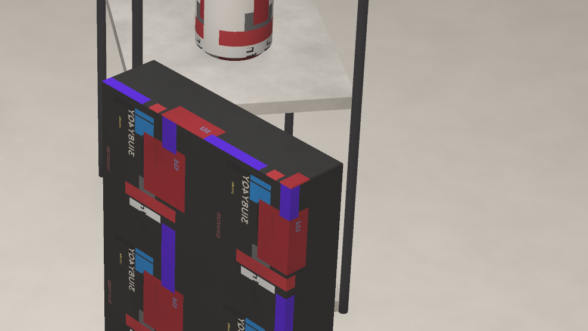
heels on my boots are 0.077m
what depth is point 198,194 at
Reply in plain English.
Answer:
The z-distance from the camera to point 198,194 is 1.42m.
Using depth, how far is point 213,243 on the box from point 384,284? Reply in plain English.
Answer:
Taking depth into account, point 213,243 on the box and point 384,284 are 0.34m apart.
